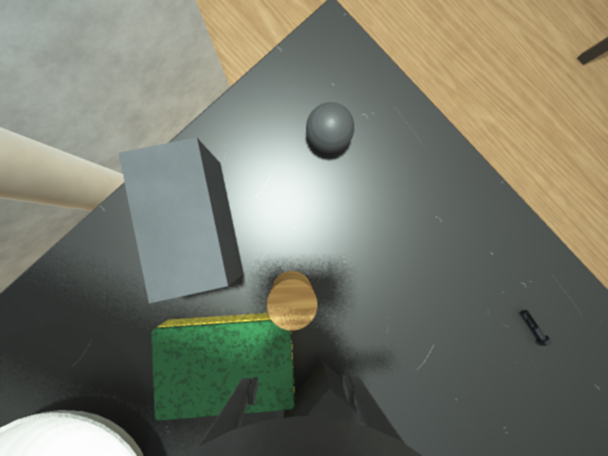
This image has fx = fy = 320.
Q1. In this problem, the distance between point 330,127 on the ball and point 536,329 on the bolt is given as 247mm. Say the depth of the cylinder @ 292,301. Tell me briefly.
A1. Along the camera's viewing axis, the cylinder @ 292,301 is 219mm out.

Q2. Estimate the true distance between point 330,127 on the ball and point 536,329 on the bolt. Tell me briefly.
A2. The 3D distance between point 330,127 on the ball and point 536,329 on the bolt comes to 247mm.

